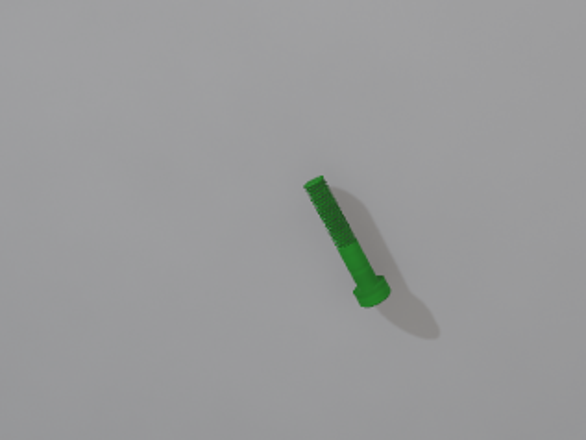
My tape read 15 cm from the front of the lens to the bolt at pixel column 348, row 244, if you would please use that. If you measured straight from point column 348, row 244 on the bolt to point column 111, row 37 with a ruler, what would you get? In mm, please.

about 59 mm

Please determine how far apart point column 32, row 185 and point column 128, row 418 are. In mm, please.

about 54 mm

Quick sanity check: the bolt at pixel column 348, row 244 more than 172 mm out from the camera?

no

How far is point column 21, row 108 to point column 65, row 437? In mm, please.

about 72 mm

